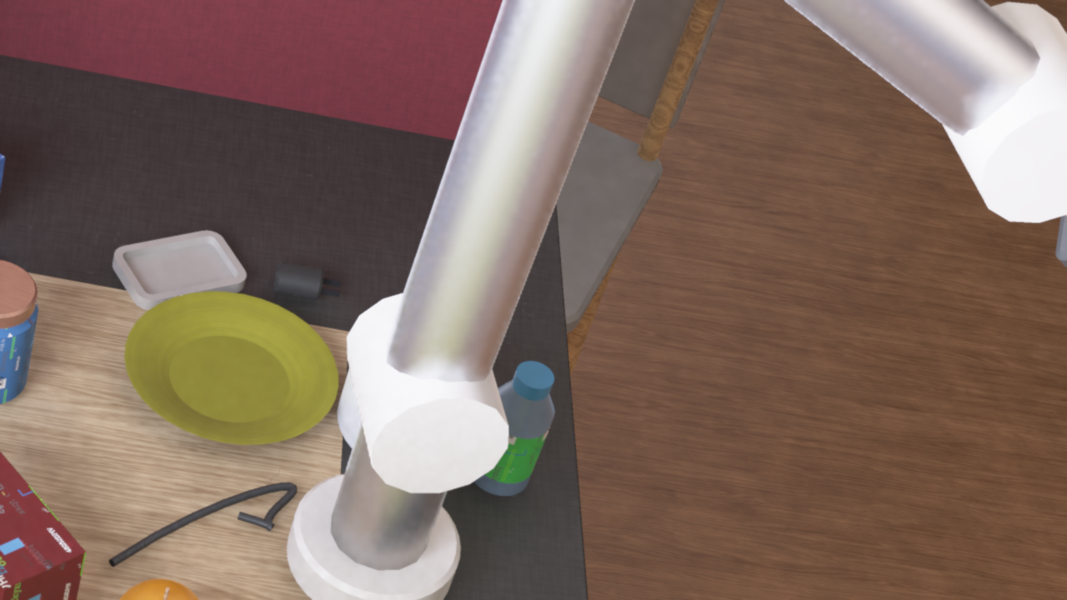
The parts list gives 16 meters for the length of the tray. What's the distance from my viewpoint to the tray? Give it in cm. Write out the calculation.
16 meters can't be right, so I'll go by the picture.
Real size ≈ 10.2 cm
Edges: (121, 280), (236, 258)
Apparent size = sqrt((236 - 121)^2 + (280 - 258)^2) = 117 px
Focal length ≈ 2180 px
Depth = focal length * real size / apparent size = 2180 * 10.2 / 117 = 190.1 cm
